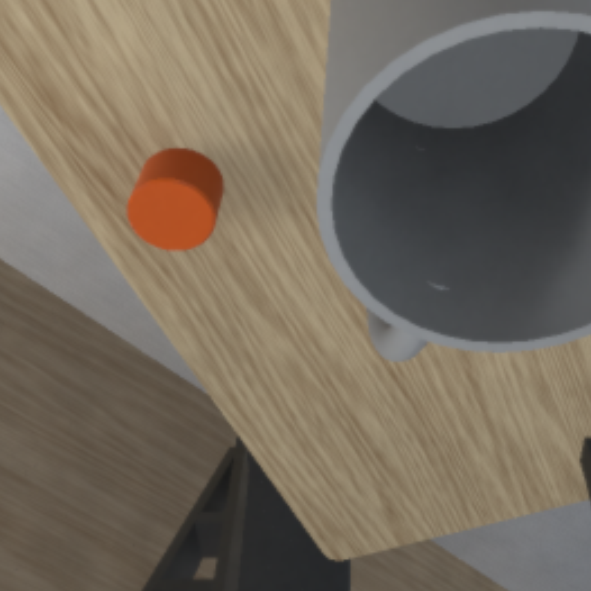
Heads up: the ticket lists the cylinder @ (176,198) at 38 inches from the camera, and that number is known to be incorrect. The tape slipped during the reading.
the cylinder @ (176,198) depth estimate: 10 inches
